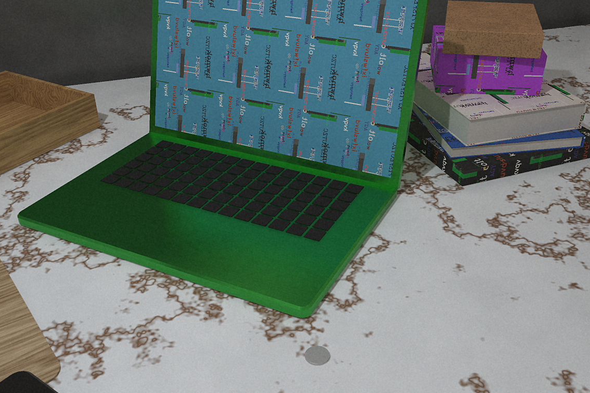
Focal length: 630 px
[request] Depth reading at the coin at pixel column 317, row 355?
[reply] Approximately 47.1 cm.
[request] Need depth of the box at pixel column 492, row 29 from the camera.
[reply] Close to 69.8 cm.
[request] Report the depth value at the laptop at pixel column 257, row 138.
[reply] The depth is 72.6 cm.
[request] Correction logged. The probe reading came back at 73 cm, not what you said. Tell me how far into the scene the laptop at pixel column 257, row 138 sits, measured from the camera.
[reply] 73 cm from the camera.
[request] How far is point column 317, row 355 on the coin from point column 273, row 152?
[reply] 30.7 cm
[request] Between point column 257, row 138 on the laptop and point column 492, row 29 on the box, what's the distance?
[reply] 29 cm
